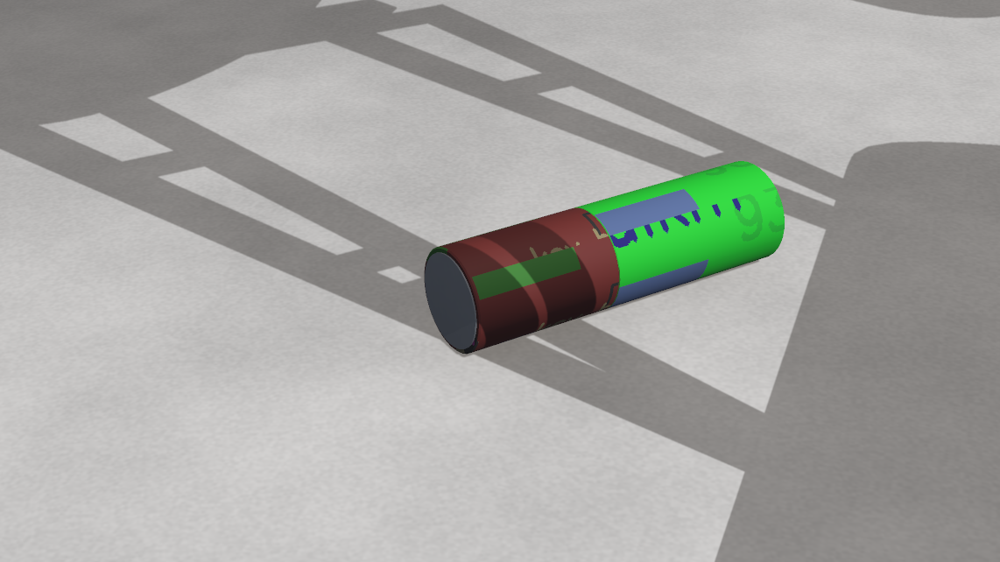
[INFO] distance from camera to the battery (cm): 18.4
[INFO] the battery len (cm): 5.2
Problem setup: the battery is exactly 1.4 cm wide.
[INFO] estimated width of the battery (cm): 1.4
